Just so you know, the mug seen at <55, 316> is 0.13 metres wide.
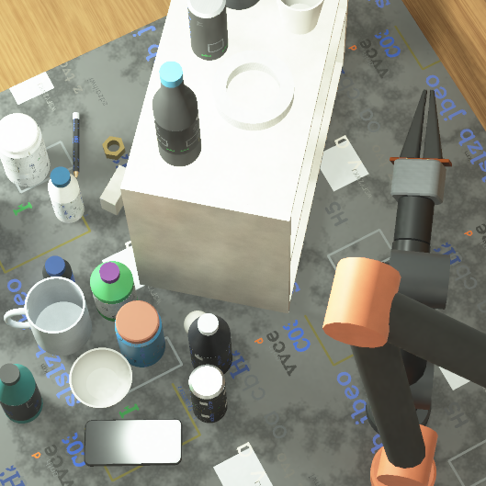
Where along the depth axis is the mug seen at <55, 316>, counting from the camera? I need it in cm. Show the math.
Physical size: about 13.0 cm (as stated)
Edge pixels: (29, 291), (83, 345)
Size in pixels = sqrt((83 - 29)^2 + (345 - 291)^2) = 76 px
Focal length: about 1810 px
Distance = focal length * physical size / size in pixels = 1810 * 13.0 / 76 = 309.6 cm
